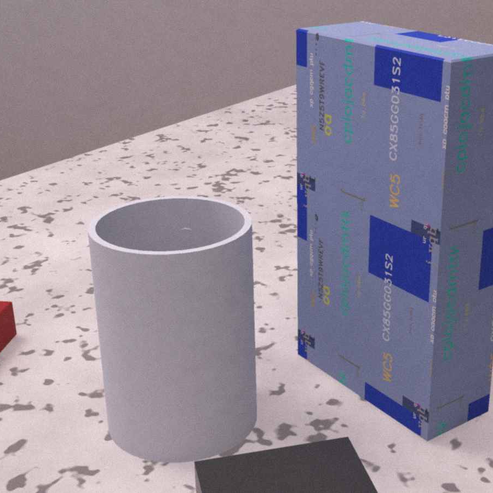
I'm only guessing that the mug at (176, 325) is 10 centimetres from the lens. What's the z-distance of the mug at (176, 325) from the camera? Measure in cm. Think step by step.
Real size: about 6.5 cm
Edge pixels: (98, 332), (254, 326)
Size in pixels = sqrt((254 - 98)^2 + (332 - 326)^2) = 156 px
Focal length: about 870 px
Distance = focal length * real size / size in pixels = 870 * 6.5 / 156 = 36.2 cm
